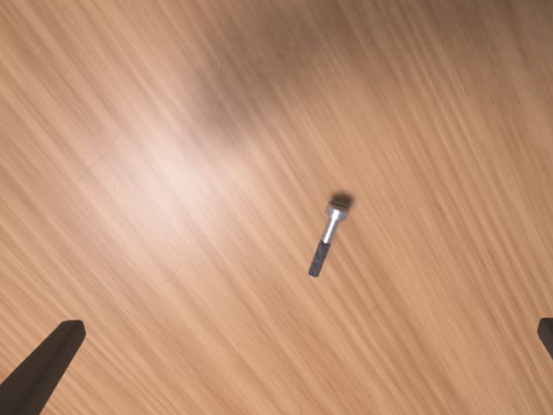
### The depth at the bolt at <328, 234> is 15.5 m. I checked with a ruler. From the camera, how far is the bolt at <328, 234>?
Roughly 15.5 centimetres. The 15.5 m figure must have the wrong number or unit.

